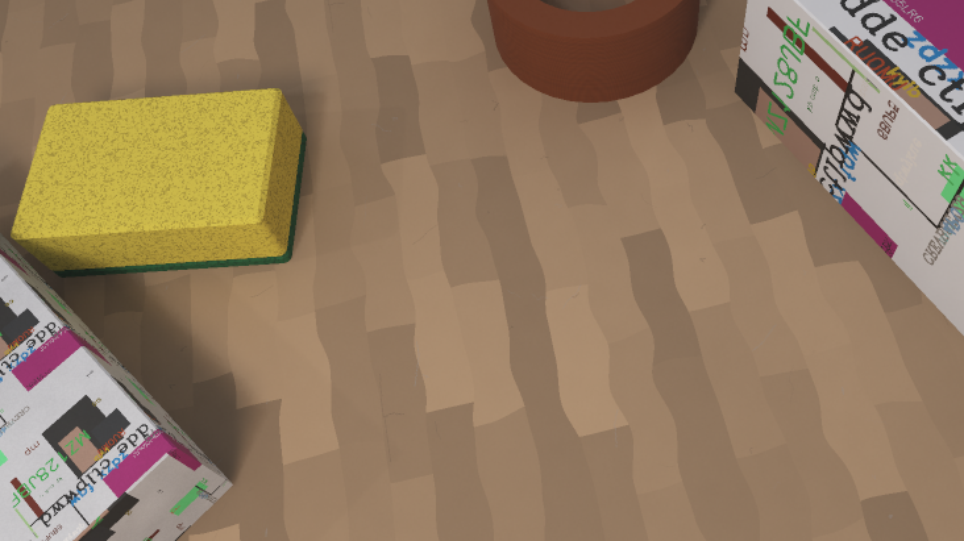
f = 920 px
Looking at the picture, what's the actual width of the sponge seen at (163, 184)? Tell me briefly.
3.1 inches, roughly.

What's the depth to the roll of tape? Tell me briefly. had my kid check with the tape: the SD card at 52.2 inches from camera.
16.4 inches, roughly.

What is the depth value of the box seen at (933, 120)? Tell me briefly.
Around 13.1 inches.

